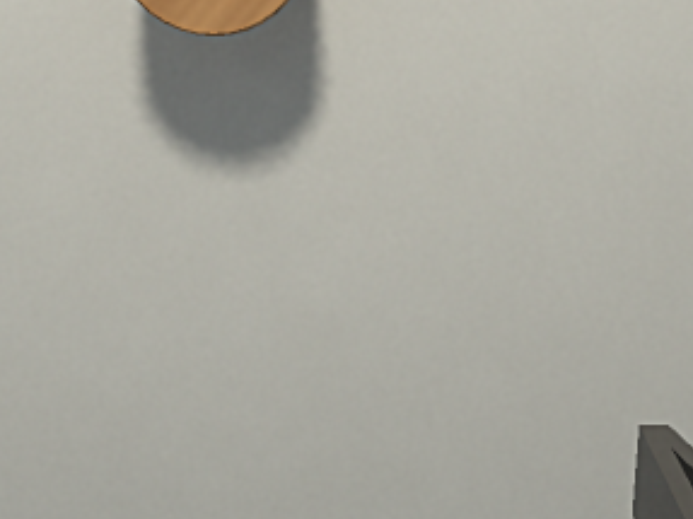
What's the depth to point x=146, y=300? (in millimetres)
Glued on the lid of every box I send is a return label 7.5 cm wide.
328mm

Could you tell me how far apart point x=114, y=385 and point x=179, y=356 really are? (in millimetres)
22mm

